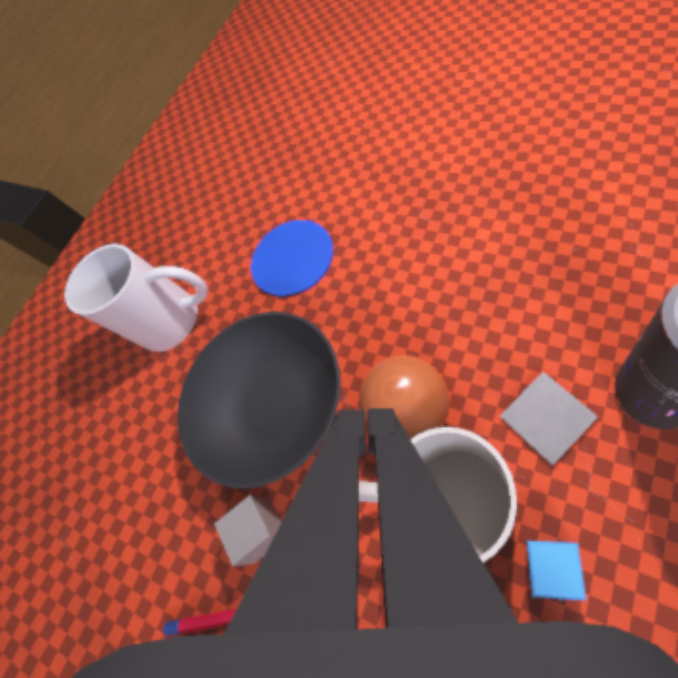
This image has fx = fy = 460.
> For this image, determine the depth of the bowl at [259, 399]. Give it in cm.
Its depth is about 41.9 centimeters.
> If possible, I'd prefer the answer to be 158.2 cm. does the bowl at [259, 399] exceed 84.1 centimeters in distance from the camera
Nope
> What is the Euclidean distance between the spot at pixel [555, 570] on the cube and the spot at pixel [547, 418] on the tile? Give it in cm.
About 9.7 centimeters, straight-line.
